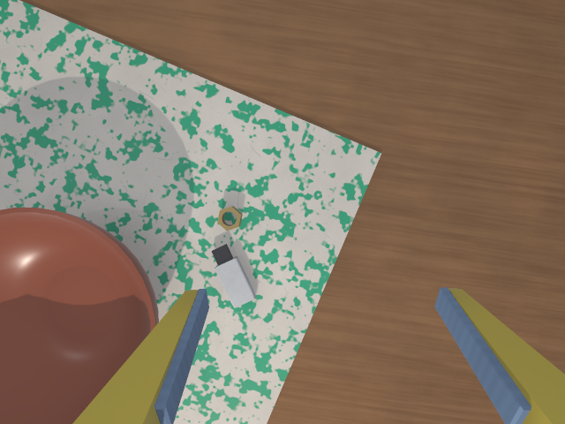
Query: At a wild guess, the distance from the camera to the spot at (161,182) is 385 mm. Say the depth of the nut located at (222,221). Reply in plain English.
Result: Along the camera's viewing axis, the nut located at (222,221) is 223 mm out.
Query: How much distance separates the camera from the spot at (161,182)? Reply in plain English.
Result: The scene depth at the spot at (161,182) is 228 mm.
